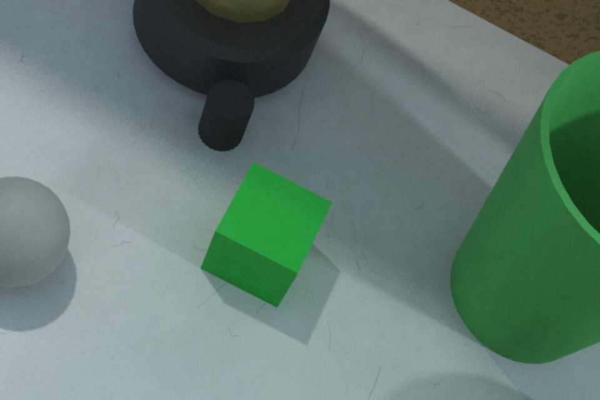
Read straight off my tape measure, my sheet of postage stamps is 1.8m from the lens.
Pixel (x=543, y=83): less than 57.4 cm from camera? yes
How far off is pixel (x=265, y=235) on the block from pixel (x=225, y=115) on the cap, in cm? 5.9 cm
